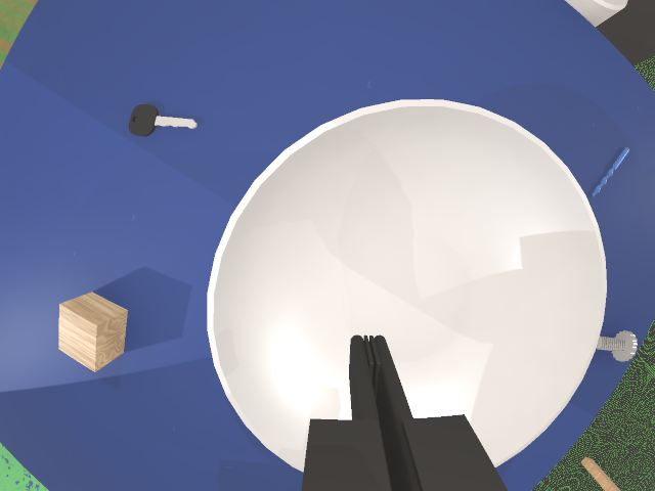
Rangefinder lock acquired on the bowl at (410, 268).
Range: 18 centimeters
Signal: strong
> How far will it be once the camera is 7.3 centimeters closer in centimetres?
10.7 centimeters.
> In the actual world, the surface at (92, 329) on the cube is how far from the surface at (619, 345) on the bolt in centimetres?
35.5 centimeters.
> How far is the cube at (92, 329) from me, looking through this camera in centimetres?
16 centimeters.
